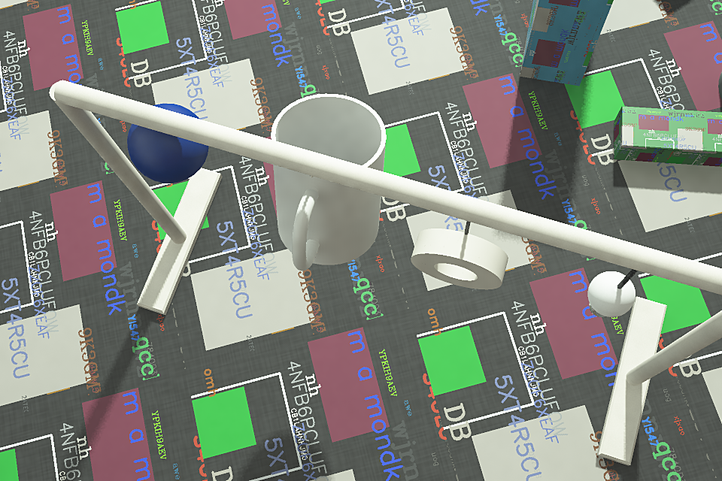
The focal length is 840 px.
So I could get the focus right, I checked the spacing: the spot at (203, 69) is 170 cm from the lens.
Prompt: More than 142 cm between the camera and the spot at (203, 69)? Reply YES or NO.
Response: YES.

